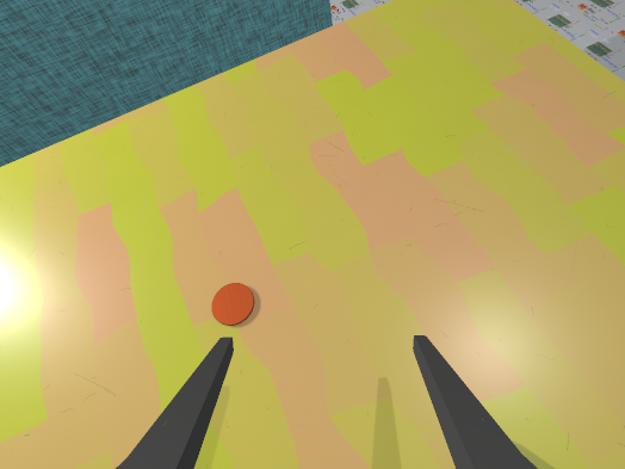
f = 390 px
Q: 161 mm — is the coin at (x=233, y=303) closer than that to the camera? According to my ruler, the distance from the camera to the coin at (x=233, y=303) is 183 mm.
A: no
